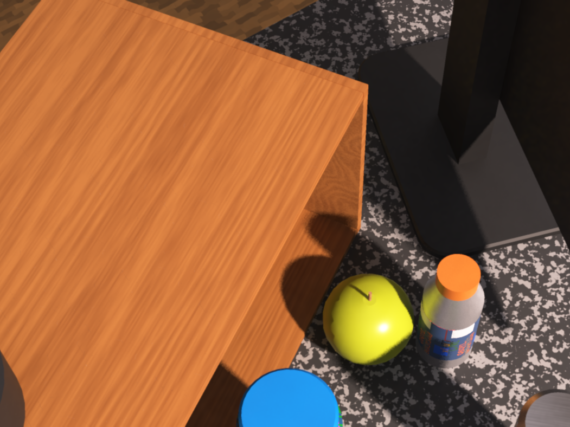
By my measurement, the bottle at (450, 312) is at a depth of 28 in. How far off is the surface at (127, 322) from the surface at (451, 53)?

13.4 in

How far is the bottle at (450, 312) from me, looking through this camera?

28 in

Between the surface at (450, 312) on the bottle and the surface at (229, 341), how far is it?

6.8 in

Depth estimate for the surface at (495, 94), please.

31.2 in

